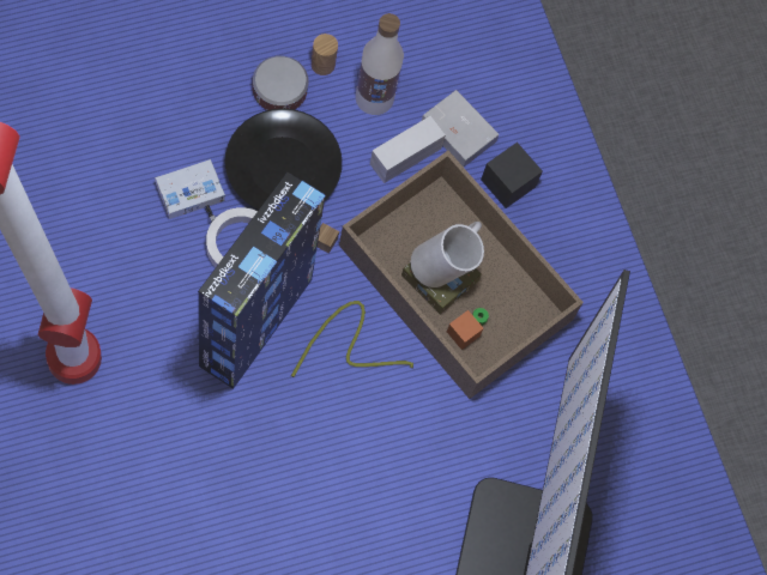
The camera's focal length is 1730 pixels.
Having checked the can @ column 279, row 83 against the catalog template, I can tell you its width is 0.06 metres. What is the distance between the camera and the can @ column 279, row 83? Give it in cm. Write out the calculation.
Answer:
Actual size ≈ 6.0 cm (as stated)
Endpoints: (253, 82), (307, 82)
Apparent size = 307 - 253 = 54 px
Depth = focal length · actual size / apparent size = 1730 · 6.0 / 54 = 192.2 cm
